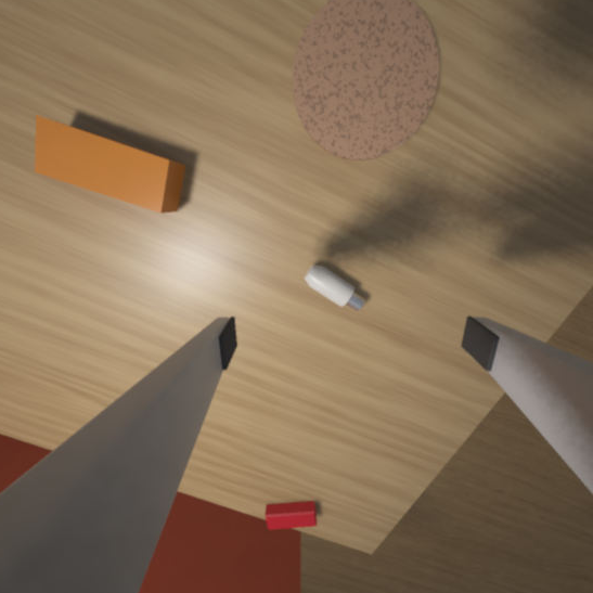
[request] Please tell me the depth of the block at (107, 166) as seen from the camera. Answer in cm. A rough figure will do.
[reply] 18cm
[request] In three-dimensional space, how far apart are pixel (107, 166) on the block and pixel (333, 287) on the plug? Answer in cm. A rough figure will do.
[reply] 16cm
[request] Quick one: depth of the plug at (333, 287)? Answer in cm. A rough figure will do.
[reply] 21cm
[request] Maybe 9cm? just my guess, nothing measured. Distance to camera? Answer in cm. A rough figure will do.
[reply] 21cm
